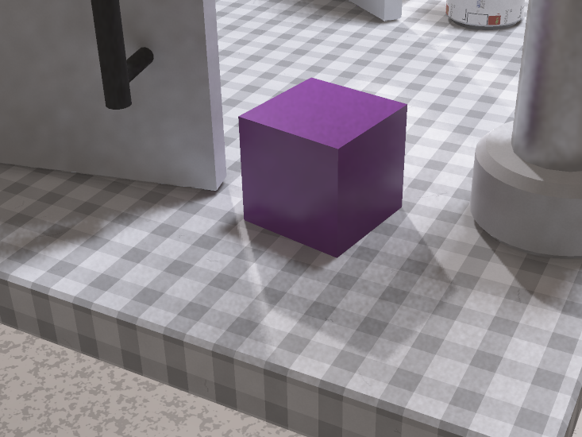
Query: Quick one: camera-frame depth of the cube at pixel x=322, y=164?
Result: about 350 mm
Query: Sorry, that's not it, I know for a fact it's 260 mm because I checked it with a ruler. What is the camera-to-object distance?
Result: 260 mm
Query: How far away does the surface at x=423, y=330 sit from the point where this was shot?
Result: about 243 mm
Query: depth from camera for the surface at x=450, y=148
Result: about 334 mm
